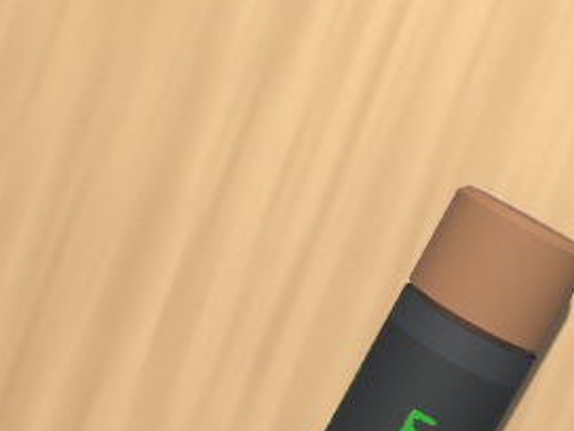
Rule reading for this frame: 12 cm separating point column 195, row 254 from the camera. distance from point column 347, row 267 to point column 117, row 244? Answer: around 2.2 cm
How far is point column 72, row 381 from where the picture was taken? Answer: around 12.3 cm
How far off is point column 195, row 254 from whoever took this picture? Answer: 12 cm
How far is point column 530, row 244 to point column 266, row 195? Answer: around 2.8 cm
